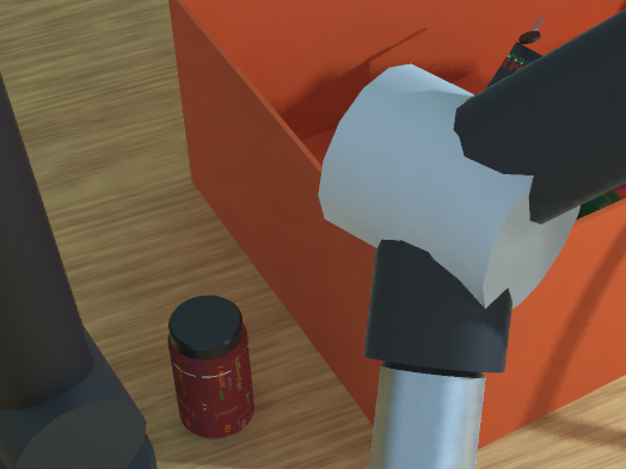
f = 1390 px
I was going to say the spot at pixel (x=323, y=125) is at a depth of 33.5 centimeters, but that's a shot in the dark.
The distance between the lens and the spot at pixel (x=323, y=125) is 137.2 centimeters.
